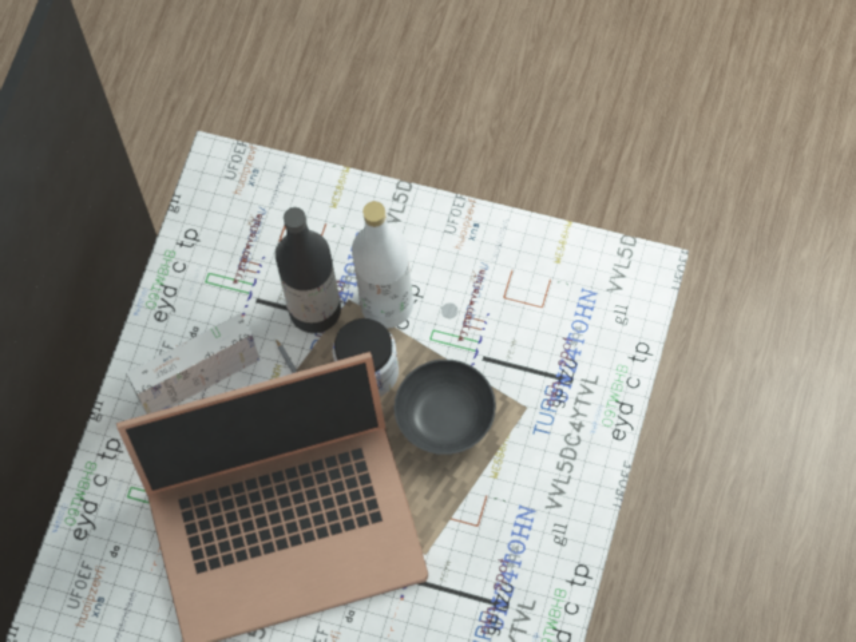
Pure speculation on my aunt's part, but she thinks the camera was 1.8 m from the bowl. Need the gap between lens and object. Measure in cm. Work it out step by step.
True span: about 13.9 cm
Endpoints: (395, 406), (495, 406)
Apparent span = 495 - 395 = 100 px
Focal length: about 2100 px
Distance from the camera = focal length * true span / apparent span = 2100 * 13.9 / 100 = 291.9 cm
